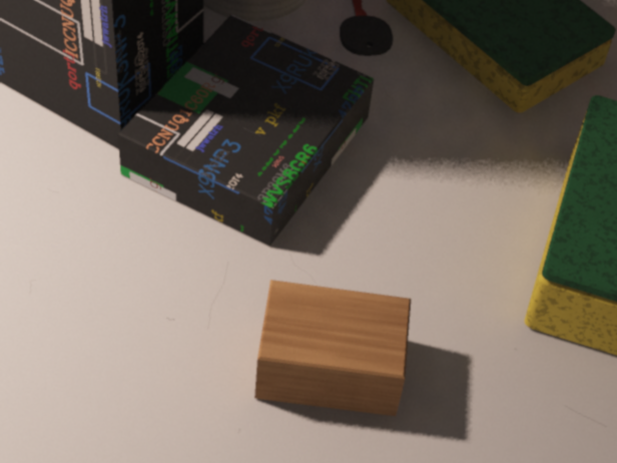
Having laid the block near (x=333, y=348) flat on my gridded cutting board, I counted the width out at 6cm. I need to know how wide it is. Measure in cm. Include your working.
True span = 6.0 cm, as given
So the width is 6.0 cm.
